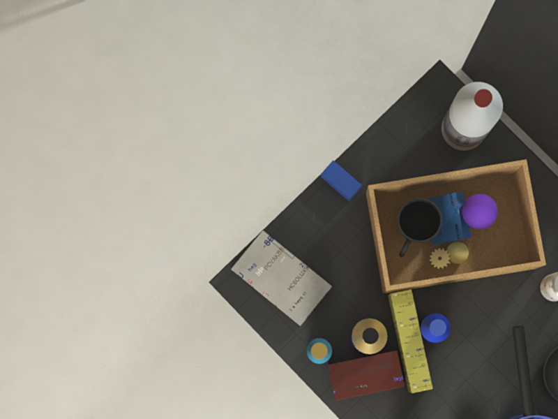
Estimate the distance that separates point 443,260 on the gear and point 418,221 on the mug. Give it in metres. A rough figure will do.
0.1m
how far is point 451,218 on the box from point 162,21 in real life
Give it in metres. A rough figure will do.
1.1m
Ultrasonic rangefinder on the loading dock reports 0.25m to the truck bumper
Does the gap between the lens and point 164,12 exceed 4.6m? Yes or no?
No
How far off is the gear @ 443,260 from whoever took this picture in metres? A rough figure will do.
2.4m
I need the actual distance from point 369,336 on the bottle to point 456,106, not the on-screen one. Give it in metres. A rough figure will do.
0.4m
